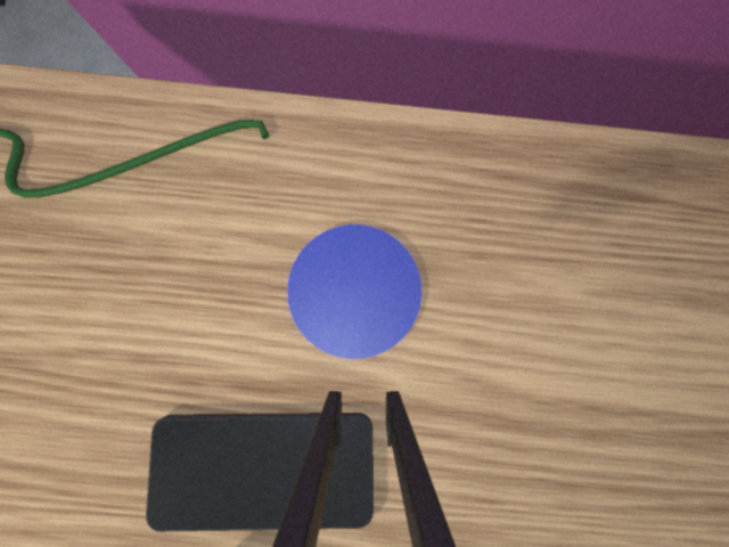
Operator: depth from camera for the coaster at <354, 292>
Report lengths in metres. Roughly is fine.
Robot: Around 0.24 m.
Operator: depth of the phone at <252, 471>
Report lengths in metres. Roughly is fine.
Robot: Depth: 0.22 m.
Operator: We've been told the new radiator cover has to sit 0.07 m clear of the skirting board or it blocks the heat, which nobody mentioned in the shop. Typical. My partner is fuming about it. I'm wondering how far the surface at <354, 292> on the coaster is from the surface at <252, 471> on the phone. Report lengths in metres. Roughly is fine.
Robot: It comes to 0.14 m.
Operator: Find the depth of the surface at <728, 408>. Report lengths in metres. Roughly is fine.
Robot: 0.24 m from the camera.
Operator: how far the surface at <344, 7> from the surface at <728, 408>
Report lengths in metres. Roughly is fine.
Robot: Roughly 0.5 m.
